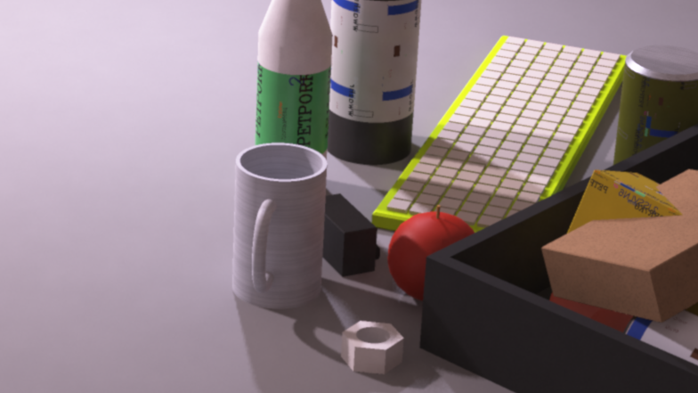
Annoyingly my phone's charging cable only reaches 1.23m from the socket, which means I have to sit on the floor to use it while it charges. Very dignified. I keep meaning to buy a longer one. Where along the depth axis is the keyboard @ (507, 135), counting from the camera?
1.88m

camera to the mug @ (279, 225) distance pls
1.57m

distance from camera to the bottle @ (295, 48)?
1.7m

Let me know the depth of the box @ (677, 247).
1.44m

